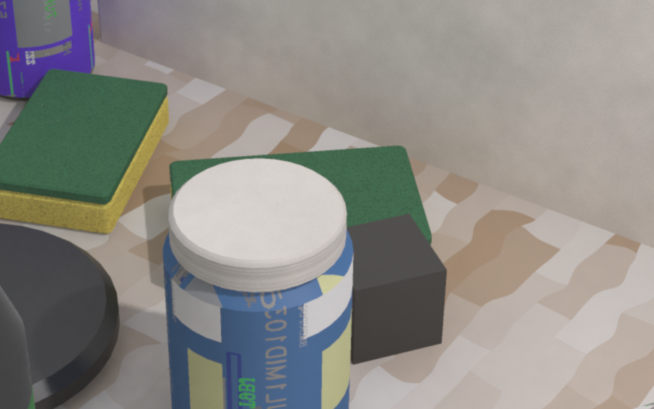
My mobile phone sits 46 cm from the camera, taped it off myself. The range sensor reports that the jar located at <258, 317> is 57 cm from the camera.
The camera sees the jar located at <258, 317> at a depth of 57 cm.
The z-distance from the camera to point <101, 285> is 68 cm.
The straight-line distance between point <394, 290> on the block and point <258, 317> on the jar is 10 cm.
